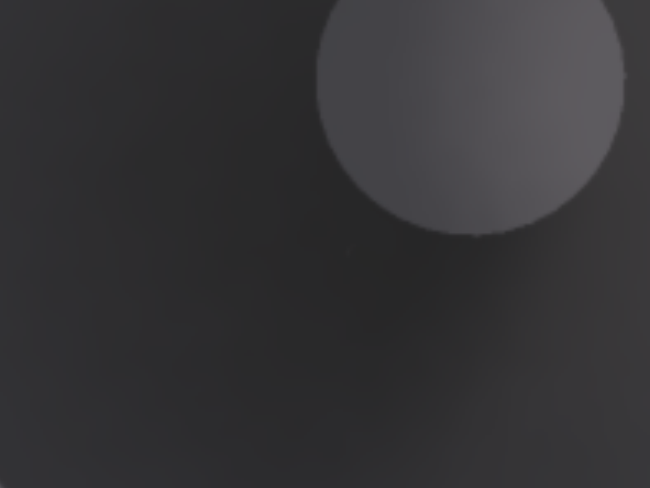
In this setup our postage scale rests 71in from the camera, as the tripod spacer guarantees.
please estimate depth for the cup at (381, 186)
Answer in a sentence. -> The cup at (381, 186) sits about 7.7in away.
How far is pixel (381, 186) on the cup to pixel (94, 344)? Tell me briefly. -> Estimated: 3.3in.
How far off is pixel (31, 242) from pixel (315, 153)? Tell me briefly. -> approx 3.1in
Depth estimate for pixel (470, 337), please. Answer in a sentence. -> Its depth is about 6.2in.
